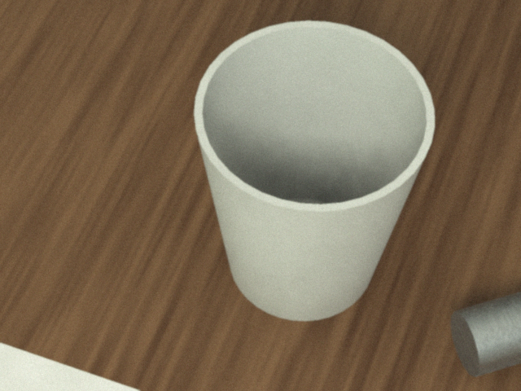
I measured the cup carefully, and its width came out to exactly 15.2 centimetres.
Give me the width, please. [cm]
15.2 cm
